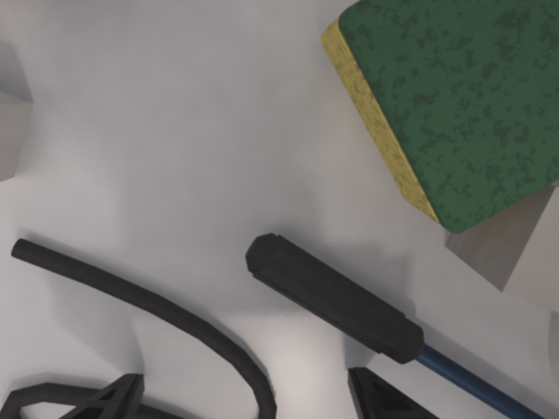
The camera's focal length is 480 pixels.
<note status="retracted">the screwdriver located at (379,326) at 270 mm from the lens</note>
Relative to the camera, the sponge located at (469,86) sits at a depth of 104 mm.
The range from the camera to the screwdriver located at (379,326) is 142 mm.
